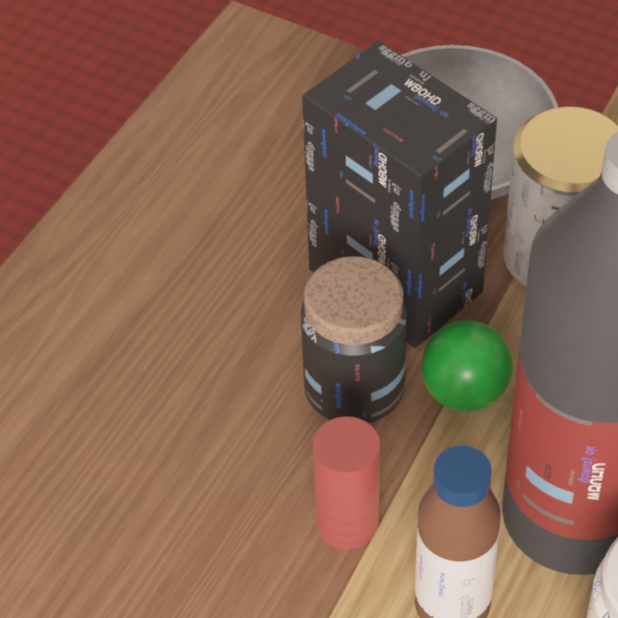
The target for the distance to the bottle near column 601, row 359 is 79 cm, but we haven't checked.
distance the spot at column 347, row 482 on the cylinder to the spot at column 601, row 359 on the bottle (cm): 18.9
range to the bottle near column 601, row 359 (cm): 85.7
